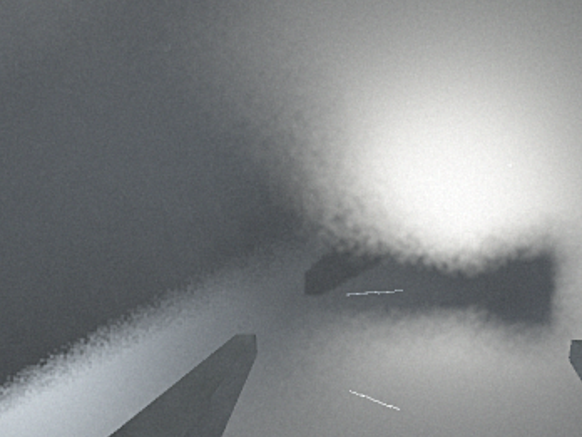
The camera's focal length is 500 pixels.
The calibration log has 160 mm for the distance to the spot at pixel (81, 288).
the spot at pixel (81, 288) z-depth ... 160 mm
